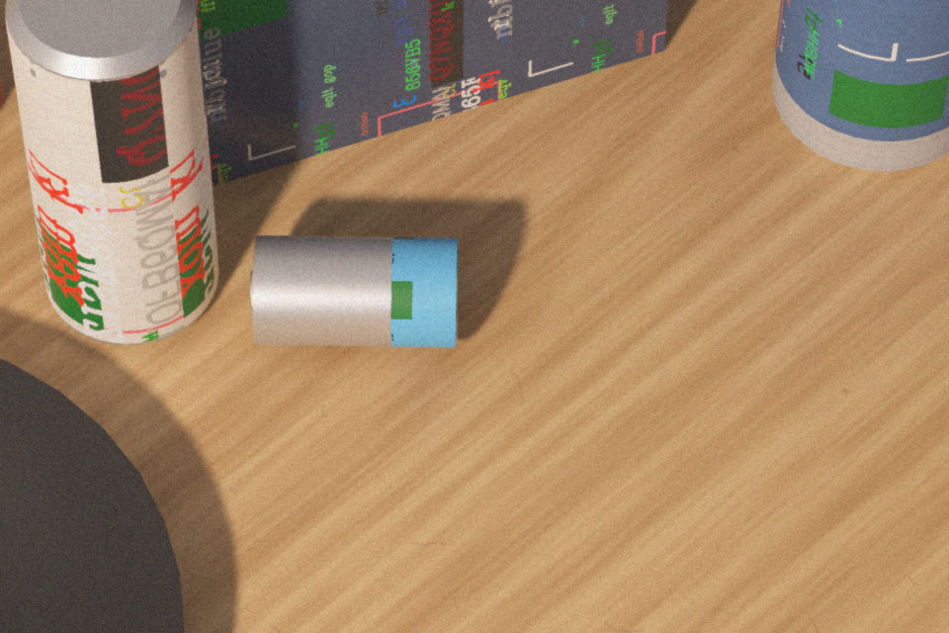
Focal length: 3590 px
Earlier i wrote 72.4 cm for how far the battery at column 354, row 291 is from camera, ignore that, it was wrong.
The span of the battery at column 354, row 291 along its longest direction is 6.2 cm.
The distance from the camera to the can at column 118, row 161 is 101.1 cm.
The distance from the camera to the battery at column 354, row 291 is 106.4 cm.
